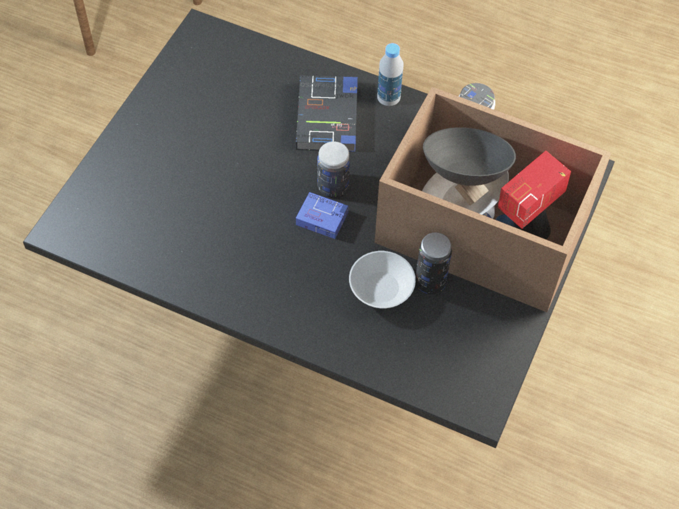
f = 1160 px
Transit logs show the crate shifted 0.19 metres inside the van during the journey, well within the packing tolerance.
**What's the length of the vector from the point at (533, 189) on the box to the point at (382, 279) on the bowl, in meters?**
0.36 metres

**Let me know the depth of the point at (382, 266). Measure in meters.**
2.36 metres

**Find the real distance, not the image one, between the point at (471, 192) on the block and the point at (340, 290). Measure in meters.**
0.33 metres

